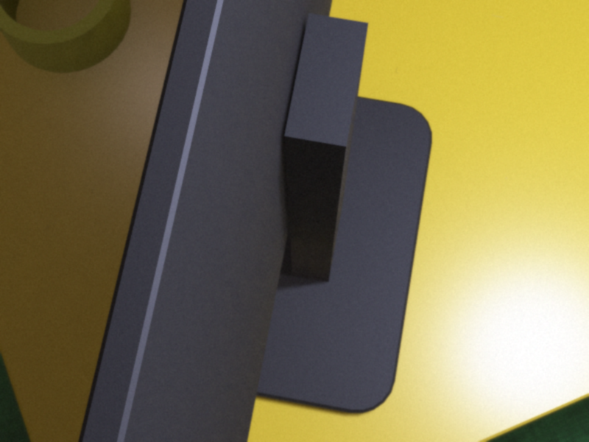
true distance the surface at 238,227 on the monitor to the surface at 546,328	40.2 centimeters
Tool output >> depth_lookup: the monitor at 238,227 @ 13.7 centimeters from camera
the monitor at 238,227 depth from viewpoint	13.7 centimeters
